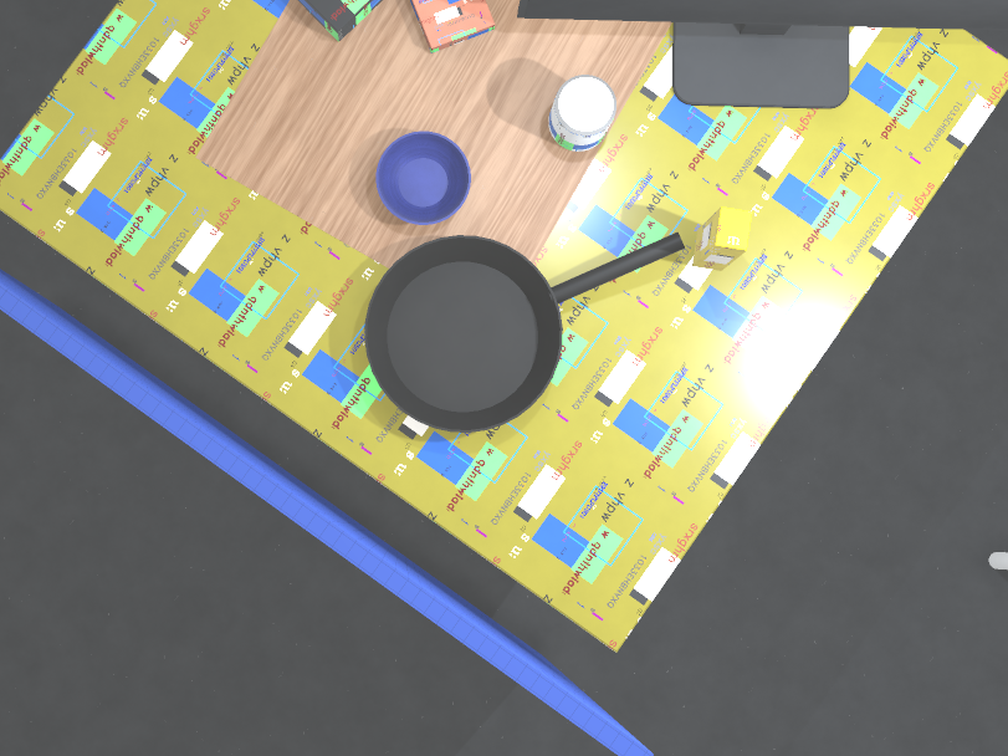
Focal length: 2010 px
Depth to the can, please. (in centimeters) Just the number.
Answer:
239
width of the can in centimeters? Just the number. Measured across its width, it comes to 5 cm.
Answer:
5
